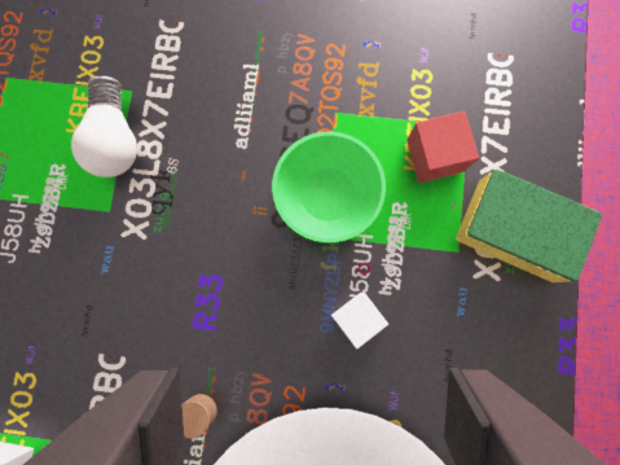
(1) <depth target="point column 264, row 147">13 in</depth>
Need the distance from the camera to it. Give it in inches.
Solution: 13 in
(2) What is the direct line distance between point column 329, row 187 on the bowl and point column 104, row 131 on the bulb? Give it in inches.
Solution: 6 in
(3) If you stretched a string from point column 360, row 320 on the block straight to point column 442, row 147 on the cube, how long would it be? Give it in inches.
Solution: 5 in
